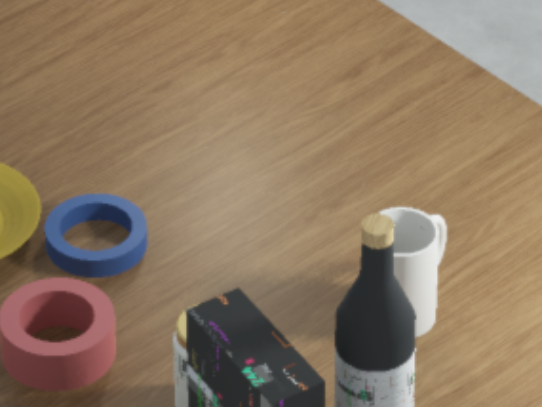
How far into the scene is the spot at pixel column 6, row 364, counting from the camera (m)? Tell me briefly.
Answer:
About 3.53m from the camera.
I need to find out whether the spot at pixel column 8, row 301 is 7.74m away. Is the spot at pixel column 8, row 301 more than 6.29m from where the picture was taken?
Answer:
No
